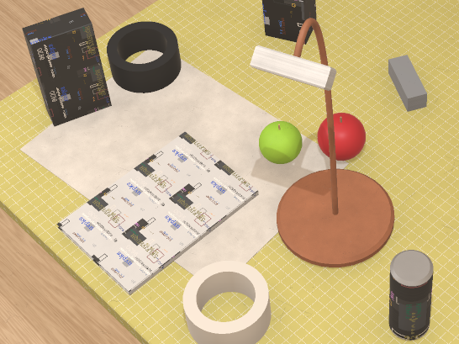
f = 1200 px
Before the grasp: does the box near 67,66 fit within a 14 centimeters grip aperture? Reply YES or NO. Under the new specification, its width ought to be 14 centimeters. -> YES
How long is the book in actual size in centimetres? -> 23
